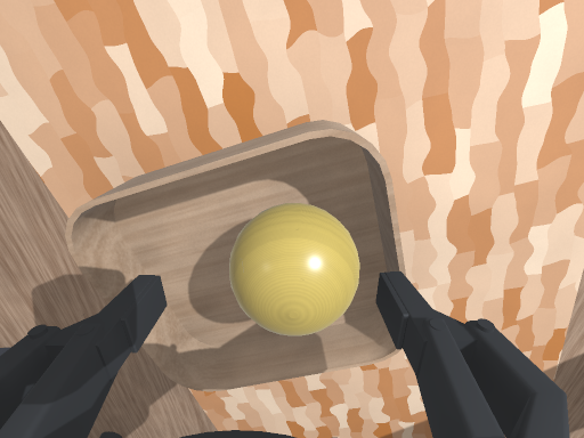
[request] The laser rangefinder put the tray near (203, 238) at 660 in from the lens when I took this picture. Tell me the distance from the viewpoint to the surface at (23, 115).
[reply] 5 in.
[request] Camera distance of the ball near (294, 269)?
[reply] 4 in.
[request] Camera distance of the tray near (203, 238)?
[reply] 660 in can't be right. It looks like about 6 in.
